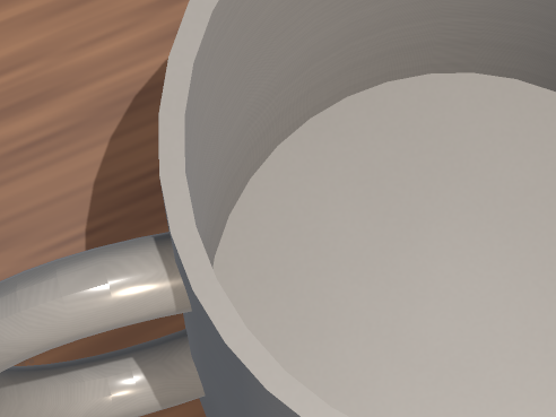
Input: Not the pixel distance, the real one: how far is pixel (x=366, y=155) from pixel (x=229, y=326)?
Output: 10.8 cm
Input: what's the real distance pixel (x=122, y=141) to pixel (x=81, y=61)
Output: 1.4 cm
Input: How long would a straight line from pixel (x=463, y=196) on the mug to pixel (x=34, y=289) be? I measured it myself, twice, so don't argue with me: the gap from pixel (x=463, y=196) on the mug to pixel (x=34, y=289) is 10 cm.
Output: 10 cm
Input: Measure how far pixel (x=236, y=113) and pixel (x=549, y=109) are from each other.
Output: 6.1 cm
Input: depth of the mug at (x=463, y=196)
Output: 38.8 cm
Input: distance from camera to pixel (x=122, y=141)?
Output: 39.4 cm
